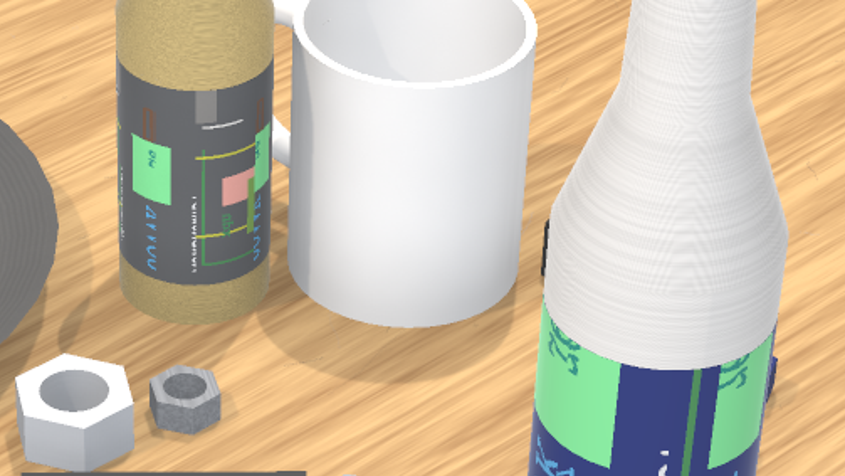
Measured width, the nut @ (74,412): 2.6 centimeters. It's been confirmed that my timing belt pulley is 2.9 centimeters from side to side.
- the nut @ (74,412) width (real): 2.6 centimeters
